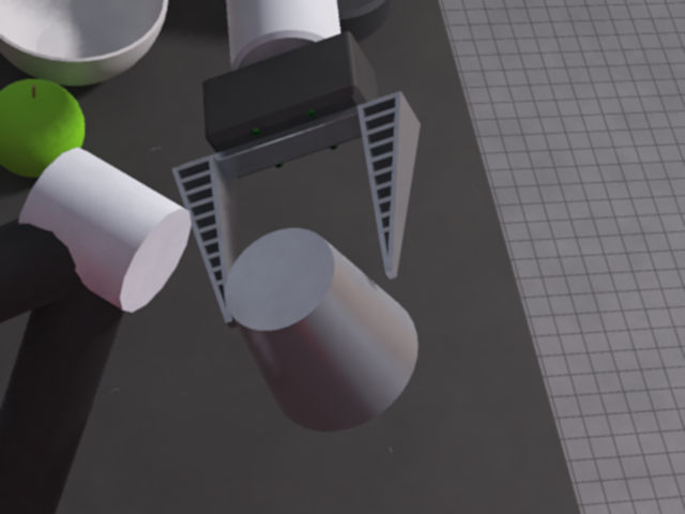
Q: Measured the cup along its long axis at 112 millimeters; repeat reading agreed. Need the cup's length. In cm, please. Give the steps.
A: Actual span = 11.2 cm (from the question)
No estimate is needed, so the answer is 11.2 cm.
